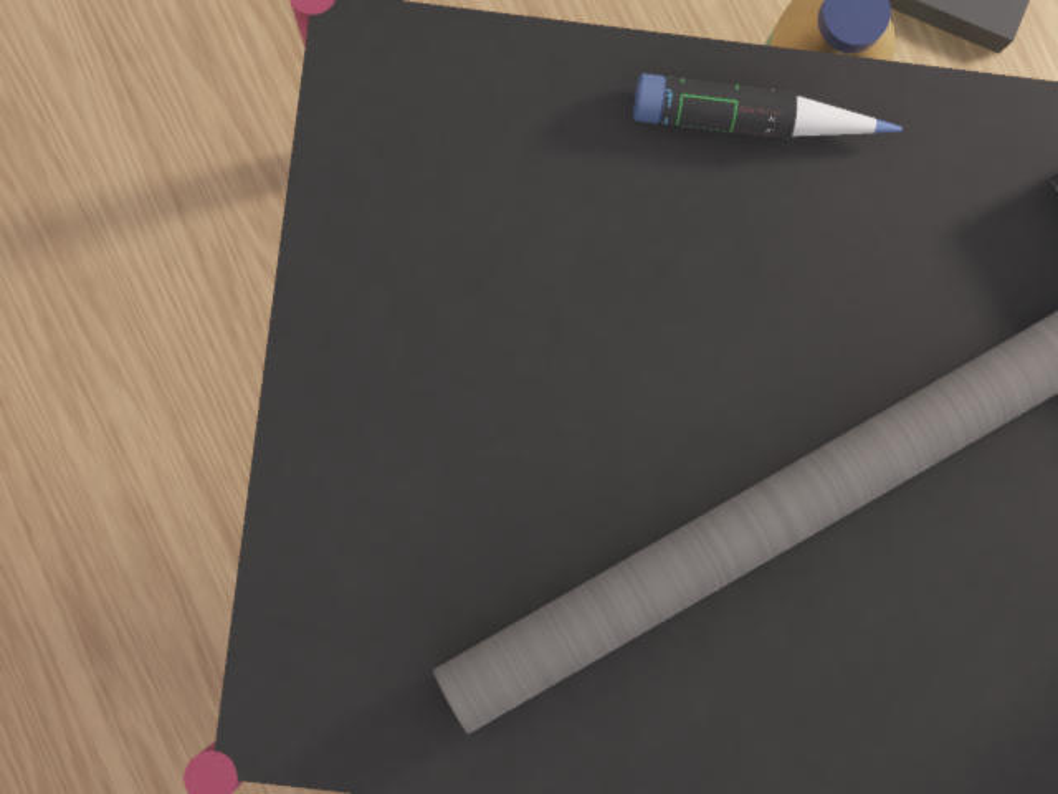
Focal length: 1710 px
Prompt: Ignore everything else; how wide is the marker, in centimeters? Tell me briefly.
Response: Something like 1.6 cm.

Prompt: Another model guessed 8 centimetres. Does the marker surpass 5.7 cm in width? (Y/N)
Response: N

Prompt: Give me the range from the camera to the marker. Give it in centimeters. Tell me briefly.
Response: The marker sits about 60.6 cm away.

